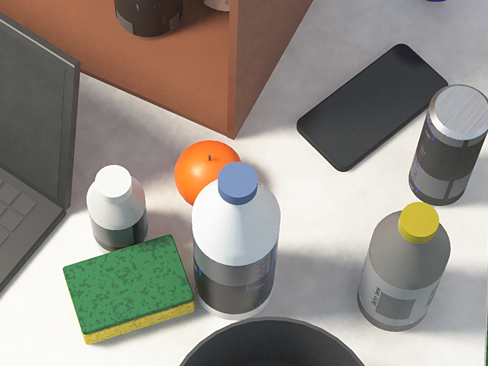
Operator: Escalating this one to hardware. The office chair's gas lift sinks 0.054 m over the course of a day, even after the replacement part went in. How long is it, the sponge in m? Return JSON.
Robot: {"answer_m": 0.099}
